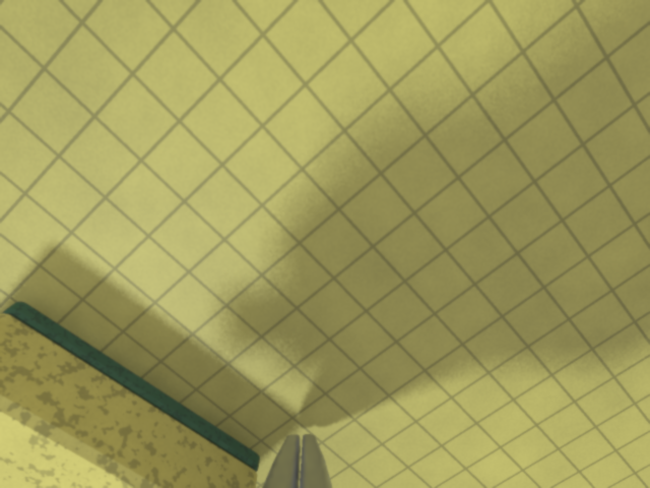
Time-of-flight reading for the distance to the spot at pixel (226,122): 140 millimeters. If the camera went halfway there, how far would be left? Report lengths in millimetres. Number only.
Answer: 70
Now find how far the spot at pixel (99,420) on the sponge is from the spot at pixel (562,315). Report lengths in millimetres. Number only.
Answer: 178
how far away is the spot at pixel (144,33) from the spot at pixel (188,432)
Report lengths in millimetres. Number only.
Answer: 147
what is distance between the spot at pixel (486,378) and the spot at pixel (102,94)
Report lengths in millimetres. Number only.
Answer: 181
